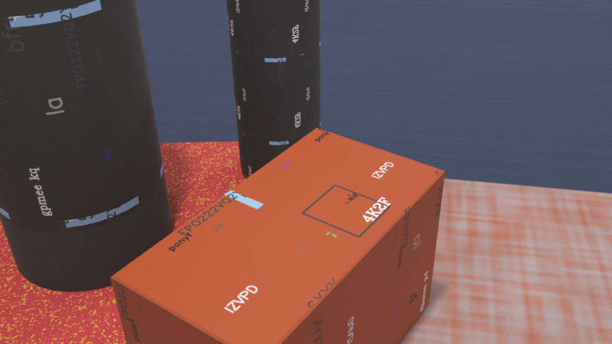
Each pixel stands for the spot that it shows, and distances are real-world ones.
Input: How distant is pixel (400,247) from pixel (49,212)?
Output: 16.7cm
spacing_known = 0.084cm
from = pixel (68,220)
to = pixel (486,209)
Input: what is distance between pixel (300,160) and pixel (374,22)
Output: 47.1cm
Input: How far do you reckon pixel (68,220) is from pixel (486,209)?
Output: That 0.084cm doesn't fit this picture. I'd estimate 23.8cm.
